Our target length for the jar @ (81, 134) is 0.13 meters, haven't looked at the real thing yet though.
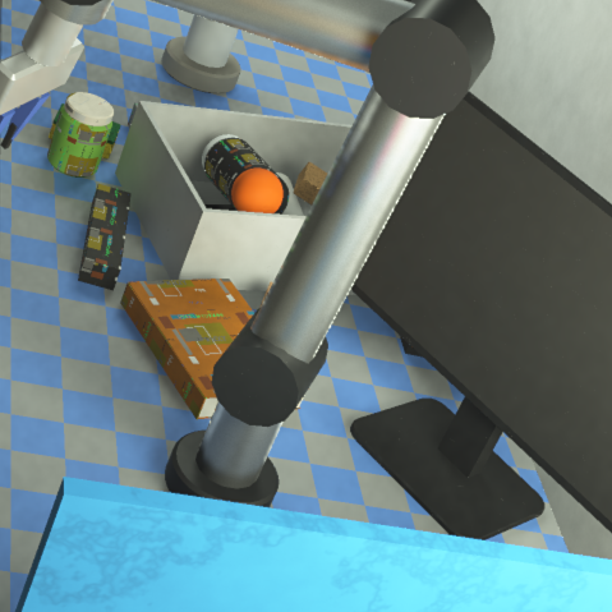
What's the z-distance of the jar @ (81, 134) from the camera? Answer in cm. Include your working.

True size ≈ 11.5 cm
Edge pixels: (67, 175), (93, 95)
Apparent size = sqrt((93 - 67)^2 + (175 - 95)^2) = 84 px
Focal length ≈ 1510 px
Distance = focal length * true size / apparent size = 1510 * 11.5 / 84 = 206.7 cm
